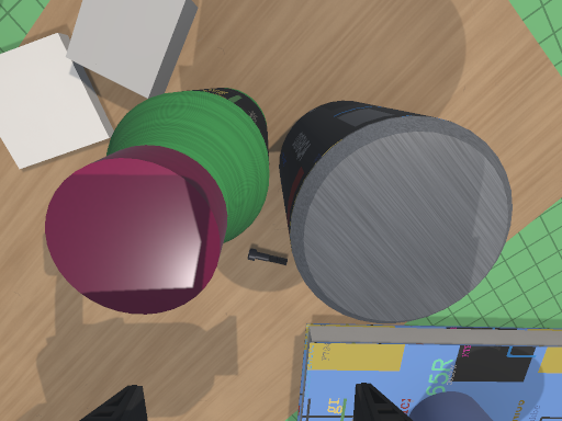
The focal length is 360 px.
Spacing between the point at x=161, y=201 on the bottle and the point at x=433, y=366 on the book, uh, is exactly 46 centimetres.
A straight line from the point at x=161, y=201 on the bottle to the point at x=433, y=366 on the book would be 46 centimetres long.
